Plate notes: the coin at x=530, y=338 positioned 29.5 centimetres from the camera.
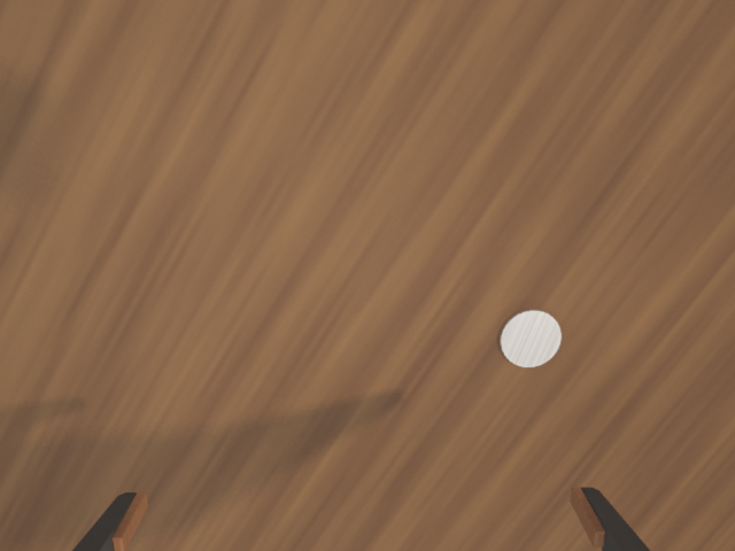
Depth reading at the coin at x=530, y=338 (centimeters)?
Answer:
29.5 centimetres.
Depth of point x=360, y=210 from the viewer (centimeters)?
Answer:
27.5 centimetres.
